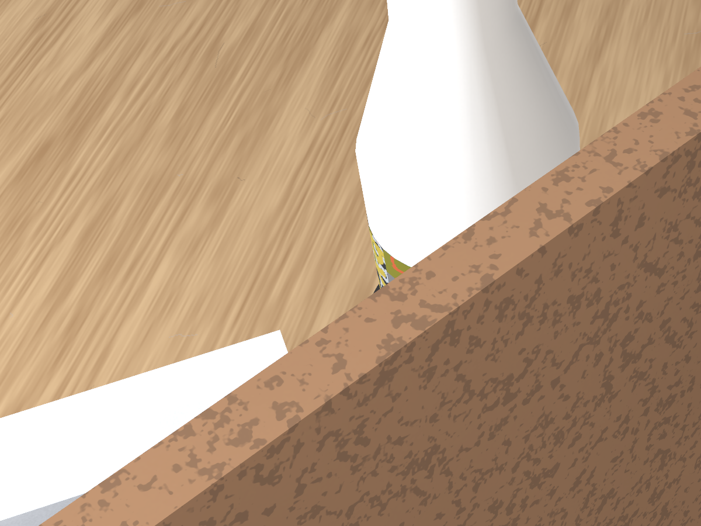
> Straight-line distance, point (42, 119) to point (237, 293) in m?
0.166 meters.
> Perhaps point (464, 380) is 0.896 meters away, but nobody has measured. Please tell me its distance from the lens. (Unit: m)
0.203 meters.
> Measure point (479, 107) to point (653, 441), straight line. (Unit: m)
0.097 meters.
